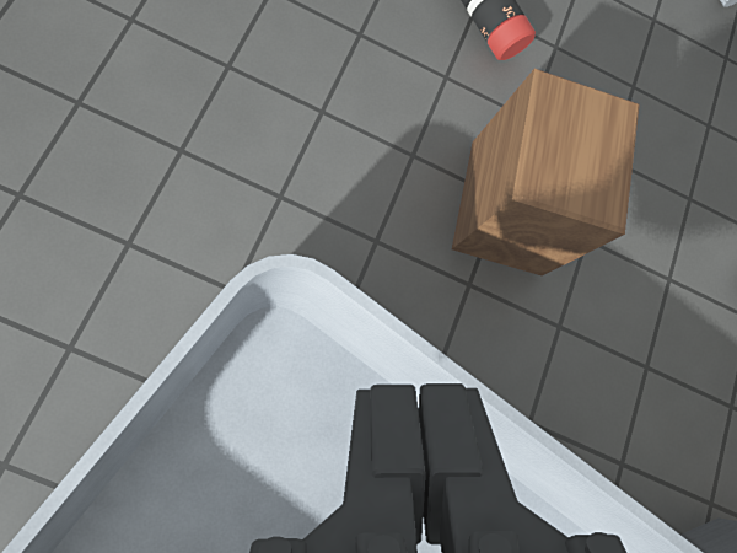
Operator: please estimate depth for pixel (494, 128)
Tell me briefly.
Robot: That's 21.3 centimeters.
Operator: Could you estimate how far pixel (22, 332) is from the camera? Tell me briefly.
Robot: Close to 19 centimeters.
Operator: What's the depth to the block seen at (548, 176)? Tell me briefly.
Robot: 18 centimeters, roughly.
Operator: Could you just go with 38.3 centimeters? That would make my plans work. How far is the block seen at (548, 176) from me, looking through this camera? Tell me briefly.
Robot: About 18 centimeters.
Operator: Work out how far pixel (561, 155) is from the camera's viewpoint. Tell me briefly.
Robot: Close to 18.2 centimeters.
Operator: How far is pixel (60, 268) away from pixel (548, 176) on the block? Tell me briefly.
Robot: Estimated: 15.1 centimeters.
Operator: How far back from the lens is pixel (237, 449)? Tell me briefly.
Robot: Roughly 19.2 centimeters.
